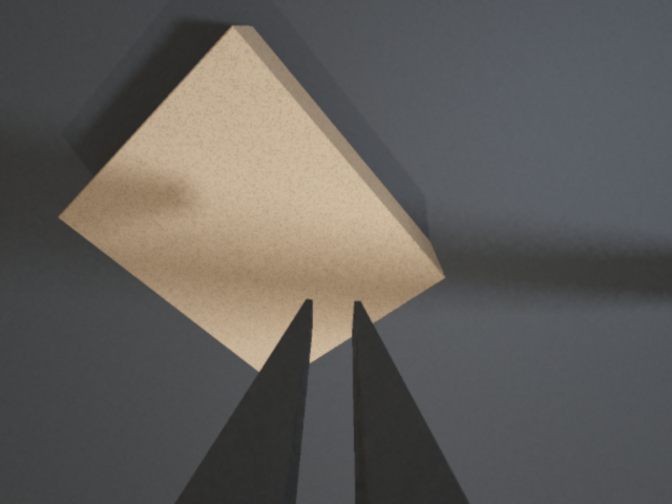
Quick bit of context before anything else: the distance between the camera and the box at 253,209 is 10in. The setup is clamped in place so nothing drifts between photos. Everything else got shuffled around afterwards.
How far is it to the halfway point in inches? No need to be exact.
5in
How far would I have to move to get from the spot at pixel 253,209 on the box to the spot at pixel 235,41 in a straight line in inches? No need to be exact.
4in
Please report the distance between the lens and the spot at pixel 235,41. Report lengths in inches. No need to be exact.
8in
